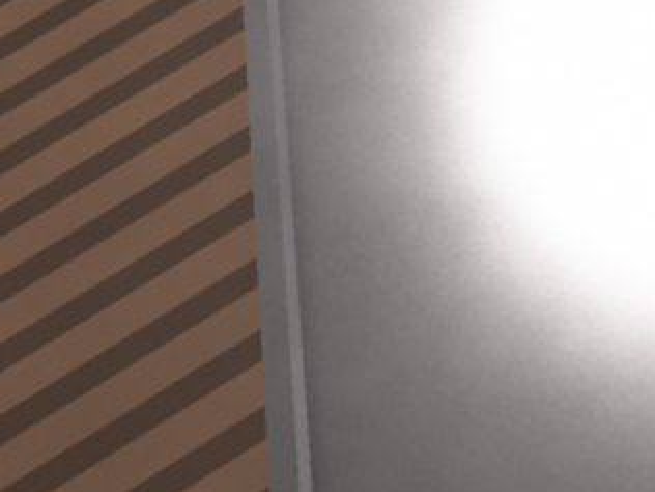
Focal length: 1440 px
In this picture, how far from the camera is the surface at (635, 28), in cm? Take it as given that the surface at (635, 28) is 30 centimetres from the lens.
The camera is 30 centimetres from the surface at (635, 28).
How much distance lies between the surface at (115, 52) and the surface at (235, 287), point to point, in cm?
Straight line: 7.5 centimetres.
